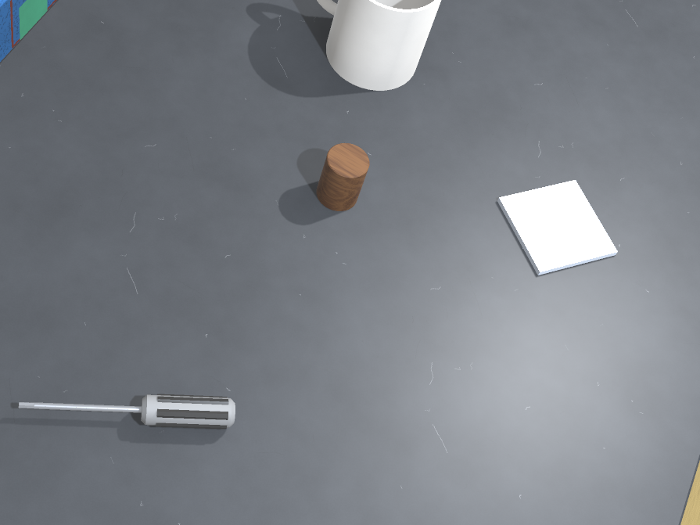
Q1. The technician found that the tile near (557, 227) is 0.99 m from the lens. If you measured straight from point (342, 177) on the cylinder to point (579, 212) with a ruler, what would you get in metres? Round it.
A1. approximately 0.21 m

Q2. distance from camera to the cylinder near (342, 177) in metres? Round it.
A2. approximately 0.92 m

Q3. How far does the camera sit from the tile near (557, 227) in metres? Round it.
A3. 0.99 m

